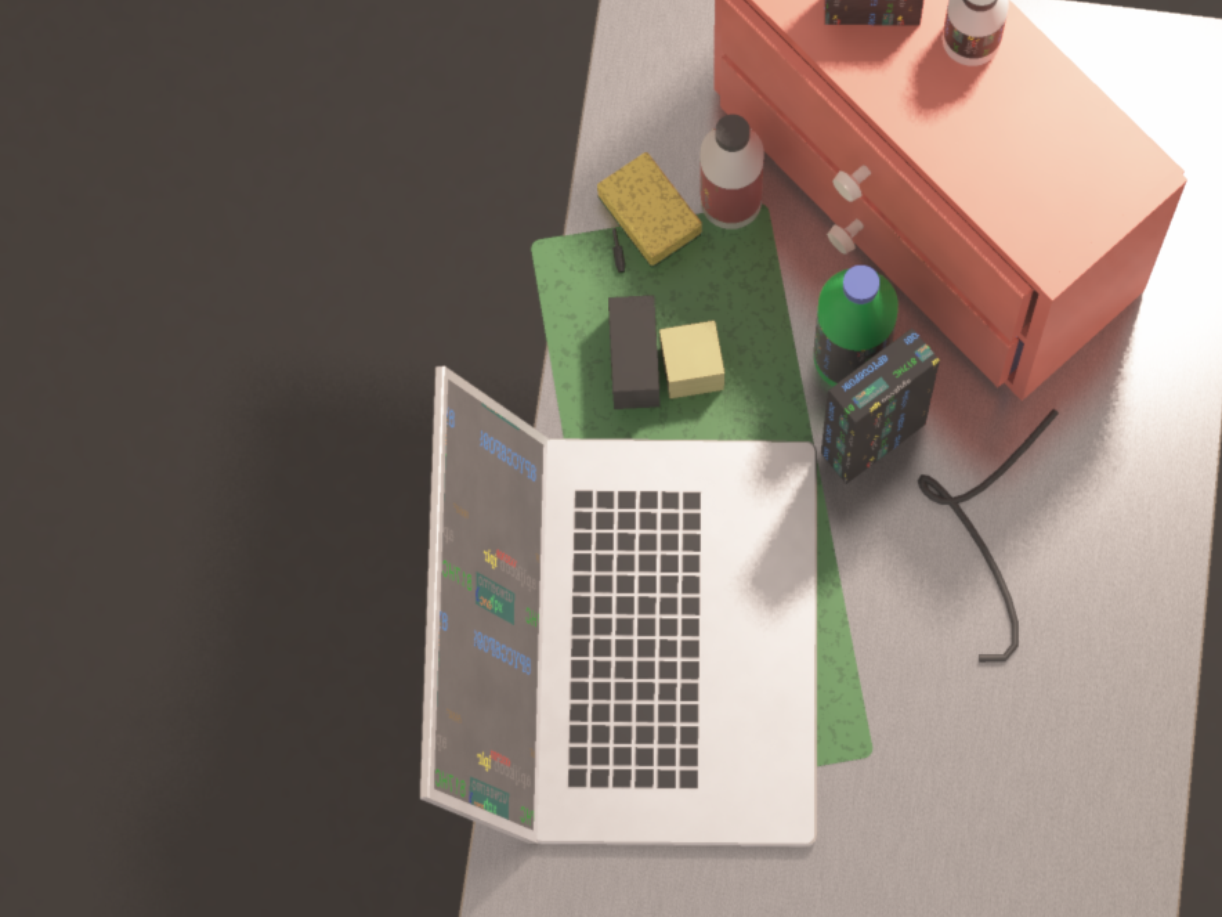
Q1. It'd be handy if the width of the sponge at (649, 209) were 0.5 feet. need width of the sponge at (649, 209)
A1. I'd put it at 0.2 feet.

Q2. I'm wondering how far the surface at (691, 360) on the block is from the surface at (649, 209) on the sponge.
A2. Roughly 0.5 feet in a straight line.

